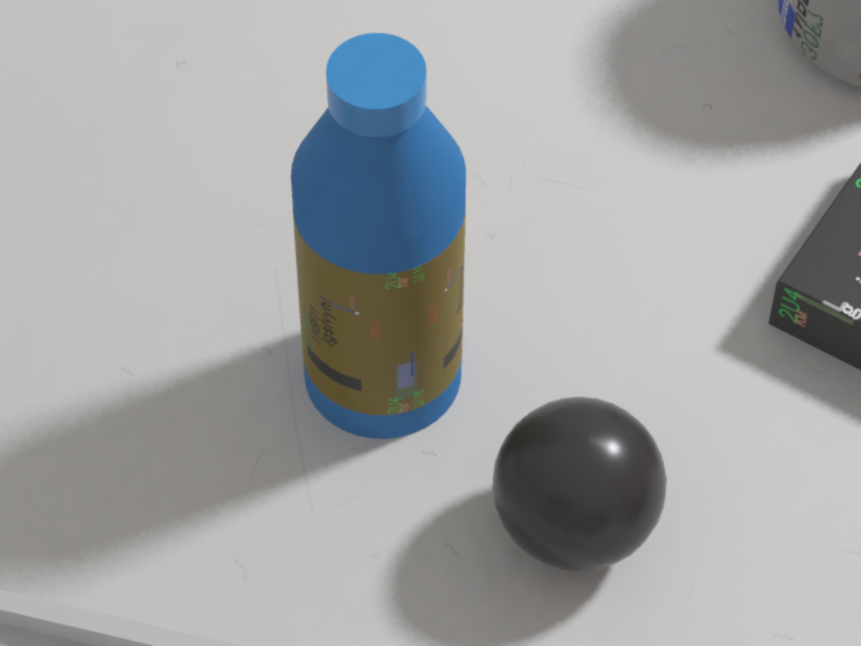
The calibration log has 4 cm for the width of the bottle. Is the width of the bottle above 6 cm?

no

